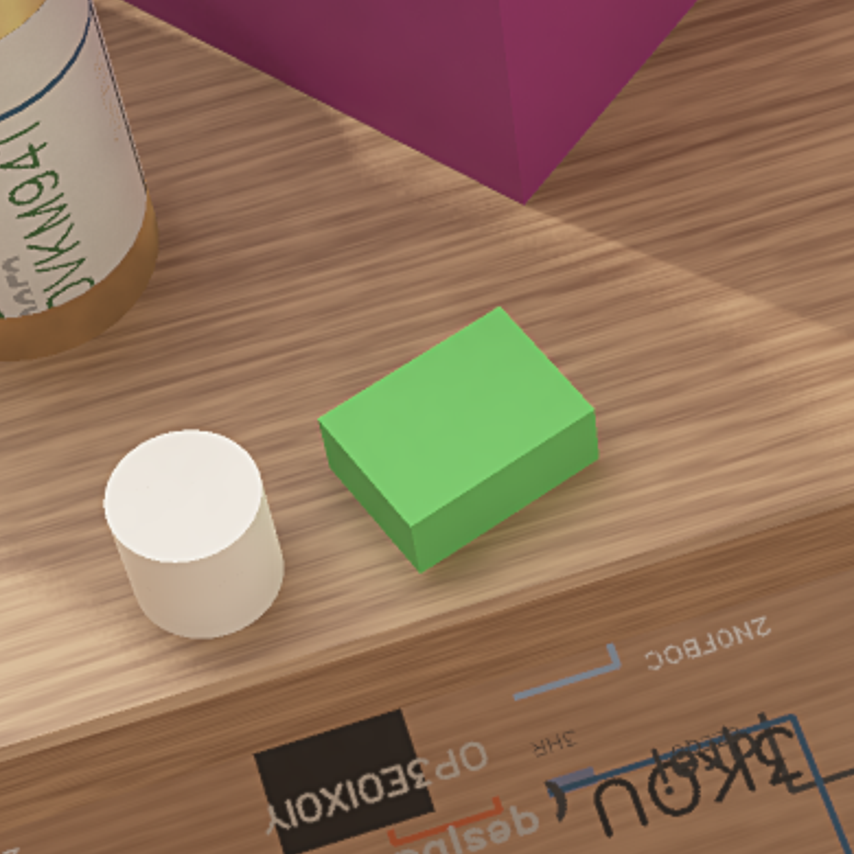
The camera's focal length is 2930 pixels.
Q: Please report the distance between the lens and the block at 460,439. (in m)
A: 0.577 m.
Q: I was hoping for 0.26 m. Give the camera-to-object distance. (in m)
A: 0.577 m.
